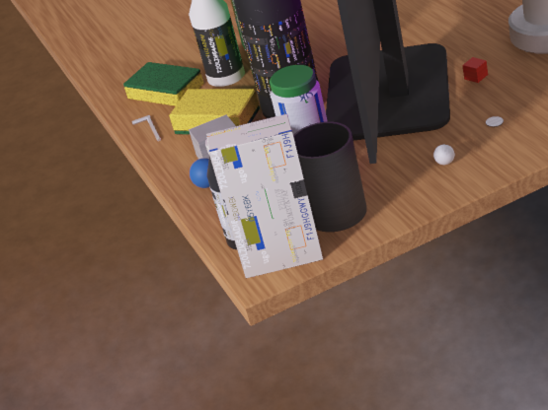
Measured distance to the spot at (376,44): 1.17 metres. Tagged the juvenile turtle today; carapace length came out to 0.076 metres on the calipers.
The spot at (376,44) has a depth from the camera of 1.17 metres.
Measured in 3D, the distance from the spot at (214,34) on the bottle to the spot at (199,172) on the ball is 0.21 metres.
